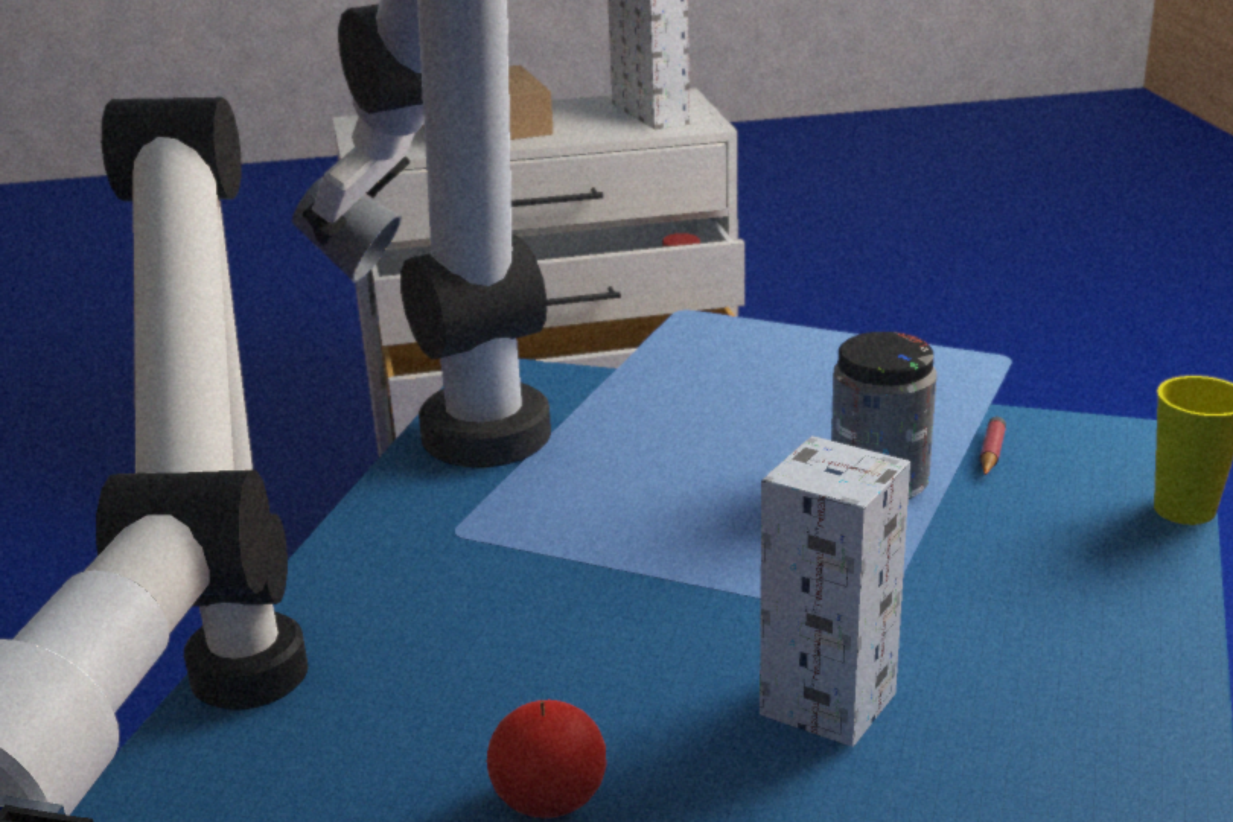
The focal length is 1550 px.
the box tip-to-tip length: 20 cm.
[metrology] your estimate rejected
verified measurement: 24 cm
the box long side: 24 cm.
